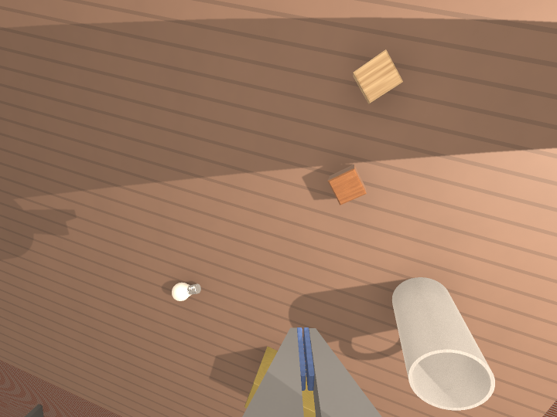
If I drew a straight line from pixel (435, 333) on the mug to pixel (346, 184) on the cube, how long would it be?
roughly 16 centimeters

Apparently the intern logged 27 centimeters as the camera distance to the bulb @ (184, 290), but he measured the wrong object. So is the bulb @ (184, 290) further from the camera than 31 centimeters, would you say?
yes

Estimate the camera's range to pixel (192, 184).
roughly 37 centimeters

